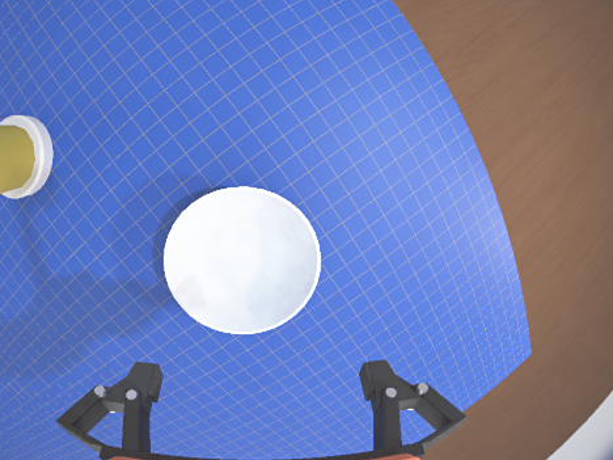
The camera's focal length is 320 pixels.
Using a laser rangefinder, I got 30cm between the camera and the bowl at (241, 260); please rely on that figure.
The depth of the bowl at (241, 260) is 30cm.
